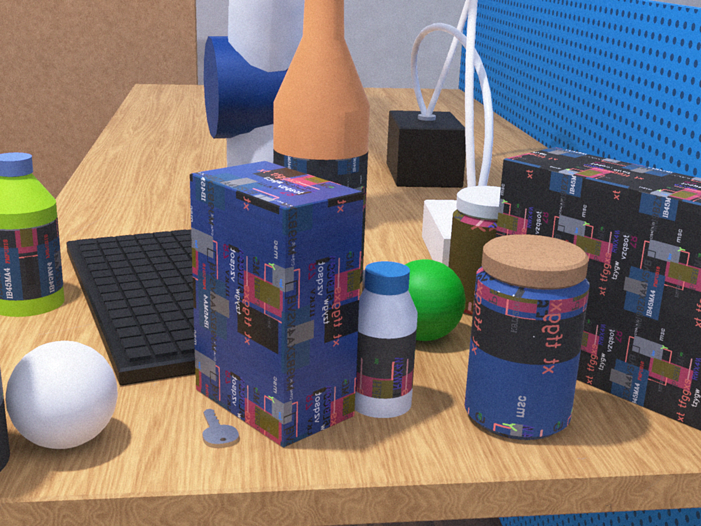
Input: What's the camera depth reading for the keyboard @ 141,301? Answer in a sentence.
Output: It's roughly 0.73 metres from the lens.
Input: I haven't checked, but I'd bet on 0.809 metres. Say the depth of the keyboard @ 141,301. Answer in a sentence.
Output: I'd say 0.73 metres.
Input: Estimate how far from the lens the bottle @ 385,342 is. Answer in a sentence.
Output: Its depth is about 0.577 metres.
